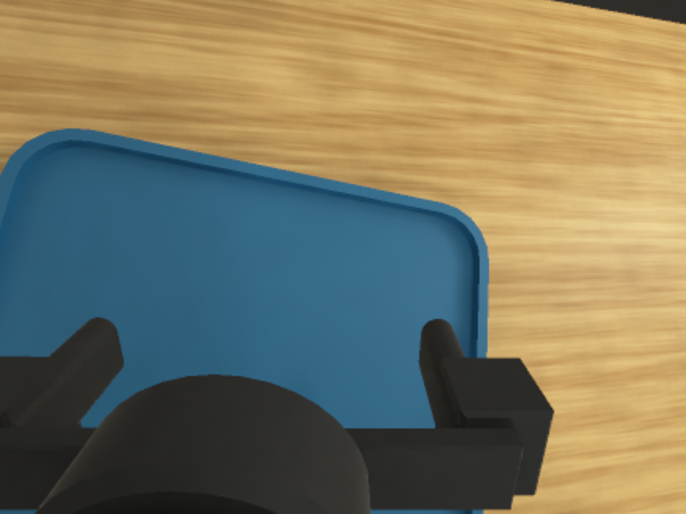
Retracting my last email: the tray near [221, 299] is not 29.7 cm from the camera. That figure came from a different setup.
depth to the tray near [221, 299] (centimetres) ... 22.2
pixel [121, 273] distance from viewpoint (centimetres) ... 21.3
